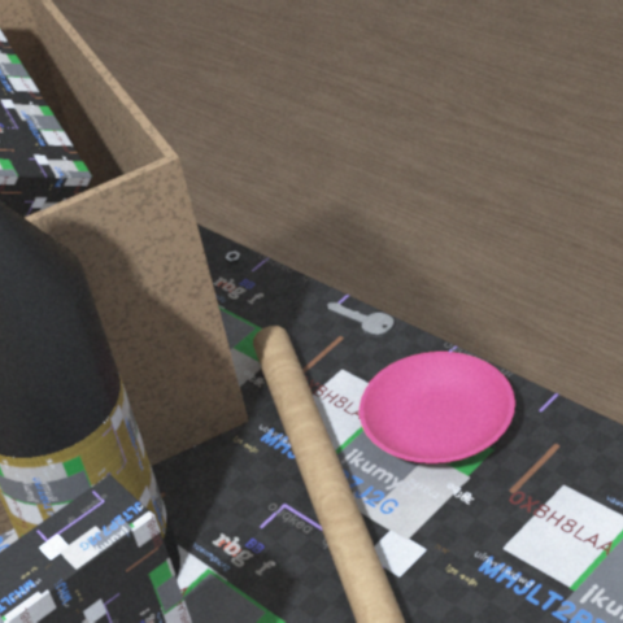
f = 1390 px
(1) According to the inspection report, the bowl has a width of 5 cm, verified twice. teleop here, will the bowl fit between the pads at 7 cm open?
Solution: Yes
